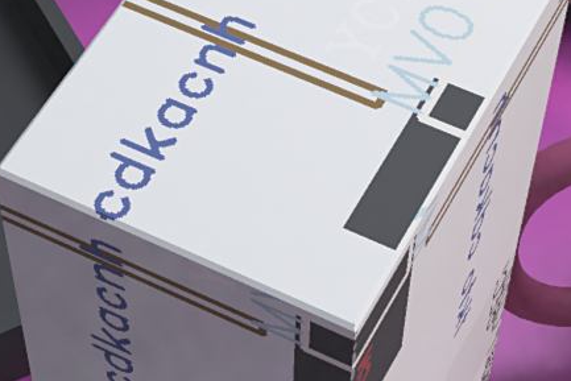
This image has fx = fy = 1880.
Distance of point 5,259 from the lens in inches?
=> 19.3 inches
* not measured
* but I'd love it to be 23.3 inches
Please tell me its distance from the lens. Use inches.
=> 19.3 inches
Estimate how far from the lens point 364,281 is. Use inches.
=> 11.4 inches
